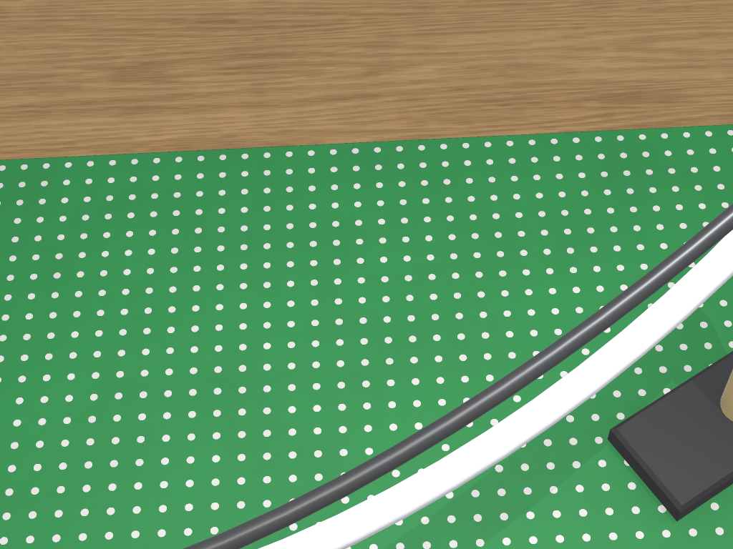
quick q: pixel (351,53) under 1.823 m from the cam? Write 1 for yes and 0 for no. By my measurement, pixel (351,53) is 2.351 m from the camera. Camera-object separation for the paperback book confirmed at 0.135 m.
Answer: 0
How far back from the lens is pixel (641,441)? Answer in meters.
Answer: approx. 0.883 m
